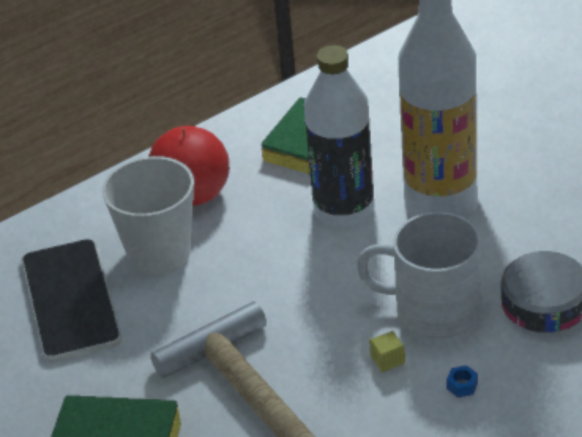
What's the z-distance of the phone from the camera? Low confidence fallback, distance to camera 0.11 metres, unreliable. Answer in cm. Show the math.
True size ≈ 7.4 cm
Endpoints: (32, 309), (109, 290)
Apparent size = sqrt((109 - 32)^2 + (309 - 290)^2) = 79 px
Focal length ≈ 1720 px
Depth = focal length * true size / apparent size = 1720 * 7.4 / 79 = 161.1 cm
